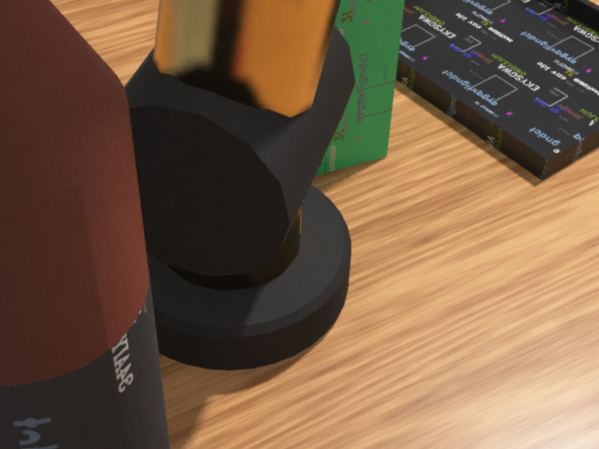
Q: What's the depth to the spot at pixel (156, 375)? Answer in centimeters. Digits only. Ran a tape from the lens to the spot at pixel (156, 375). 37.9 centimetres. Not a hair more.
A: 37.9
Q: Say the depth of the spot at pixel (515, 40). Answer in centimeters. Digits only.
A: 73.6
